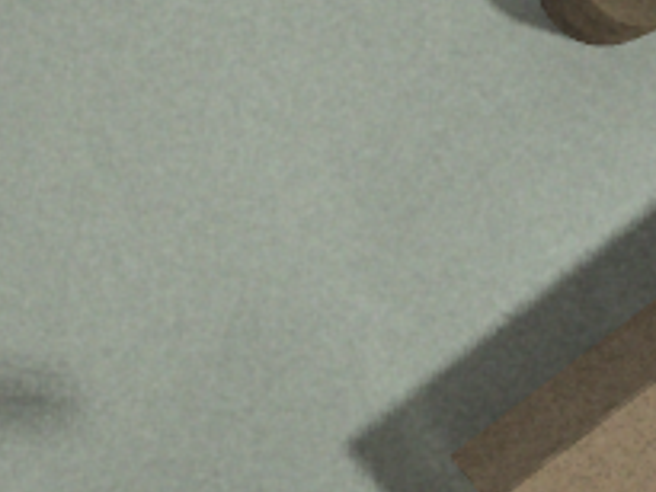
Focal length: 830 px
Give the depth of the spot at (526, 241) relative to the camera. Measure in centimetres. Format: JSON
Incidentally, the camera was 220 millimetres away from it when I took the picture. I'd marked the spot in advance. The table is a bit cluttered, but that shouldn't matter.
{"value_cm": 22}

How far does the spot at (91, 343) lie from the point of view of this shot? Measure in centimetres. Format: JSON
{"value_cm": 20.8}

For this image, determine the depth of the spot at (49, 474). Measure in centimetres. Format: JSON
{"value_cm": 20.8}

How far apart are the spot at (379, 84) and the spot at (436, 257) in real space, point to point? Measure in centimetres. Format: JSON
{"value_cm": 4.5}

